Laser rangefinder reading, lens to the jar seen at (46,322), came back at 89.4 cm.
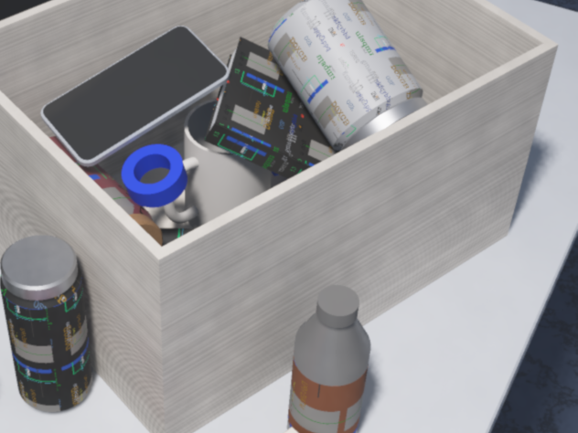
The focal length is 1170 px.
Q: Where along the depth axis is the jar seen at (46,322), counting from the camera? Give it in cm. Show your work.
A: Distance = 89.4 cm, as given
Answer: 89.4 cm
